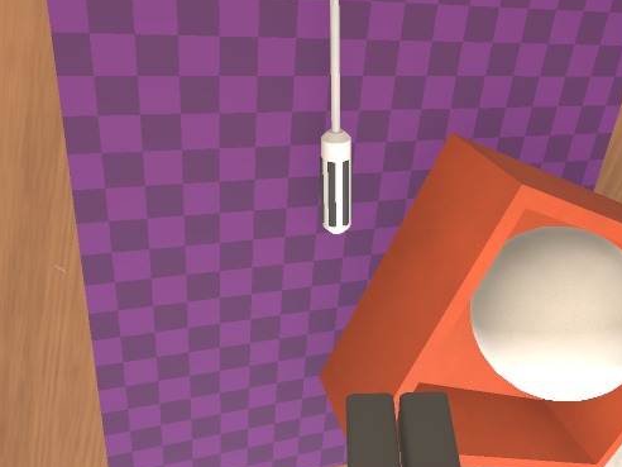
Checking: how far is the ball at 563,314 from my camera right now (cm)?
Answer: 21.5 centimetres.
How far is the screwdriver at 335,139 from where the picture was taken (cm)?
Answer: 21.2 centimetres.
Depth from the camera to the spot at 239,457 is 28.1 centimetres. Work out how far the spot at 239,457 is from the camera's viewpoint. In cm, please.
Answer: 28.1 centimetres.
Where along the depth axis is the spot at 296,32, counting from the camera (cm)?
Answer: 19.1 centimetres.
